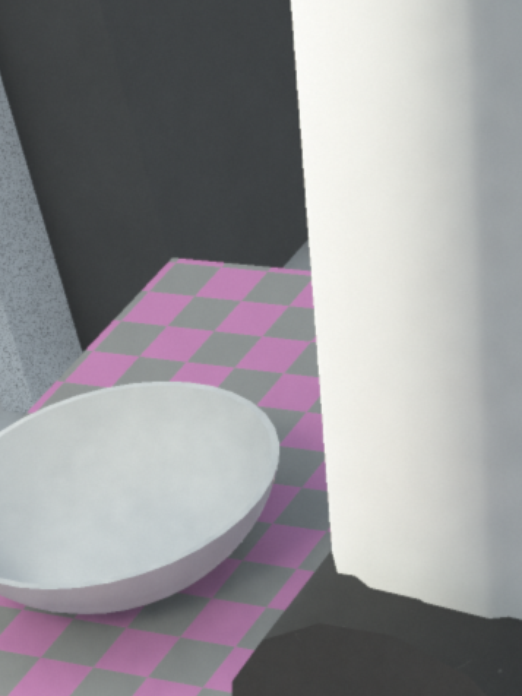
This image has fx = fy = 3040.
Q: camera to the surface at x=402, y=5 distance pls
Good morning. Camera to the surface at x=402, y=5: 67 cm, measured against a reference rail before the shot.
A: 67 cm
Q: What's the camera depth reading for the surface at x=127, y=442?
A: about 123.8 cm
